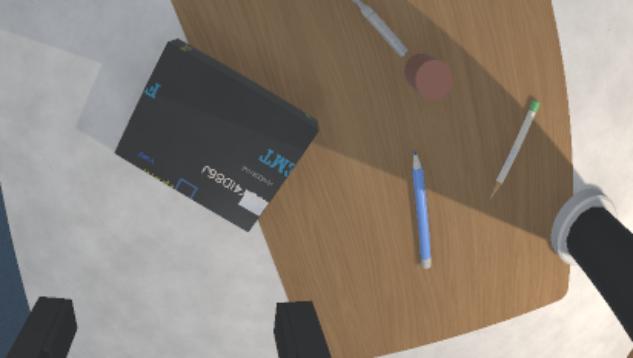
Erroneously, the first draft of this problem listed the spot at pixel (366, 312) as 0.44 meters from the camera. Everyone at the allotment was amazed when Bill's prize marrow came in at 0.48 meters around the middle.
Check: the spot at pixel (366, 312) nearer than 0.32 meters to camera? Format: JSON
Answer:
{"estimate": false}
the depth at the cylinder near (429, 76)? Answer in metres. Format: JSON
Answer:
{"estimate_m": 0.34}
